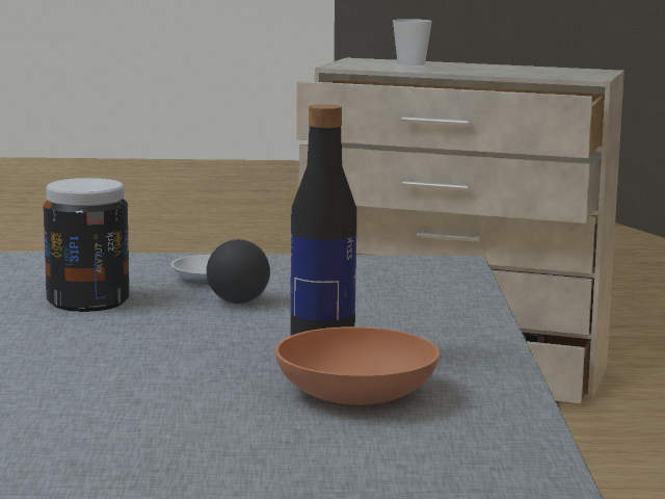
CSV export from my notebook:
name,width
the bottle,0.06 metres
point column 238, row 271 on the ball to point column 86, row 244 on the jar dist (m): 0.16
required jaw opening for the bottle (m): 0.06
